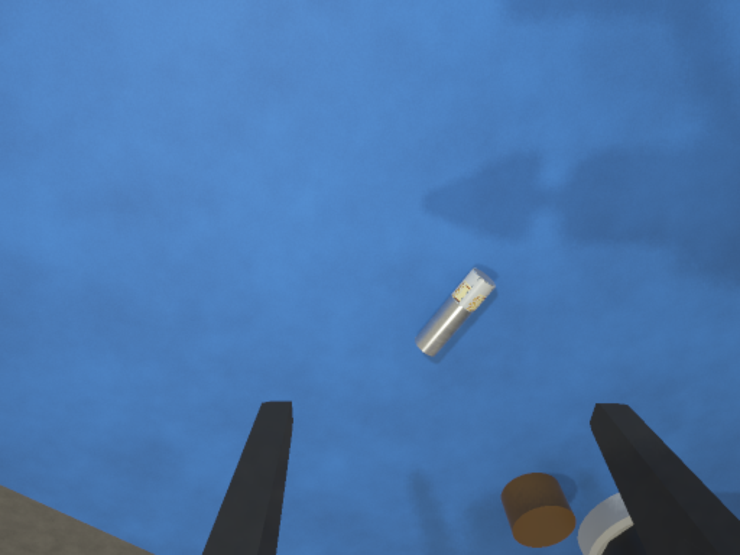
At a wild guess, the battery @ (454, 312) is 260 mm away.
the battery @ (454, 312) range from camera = 239 mm
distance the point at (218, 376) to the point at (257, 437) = 184 mm
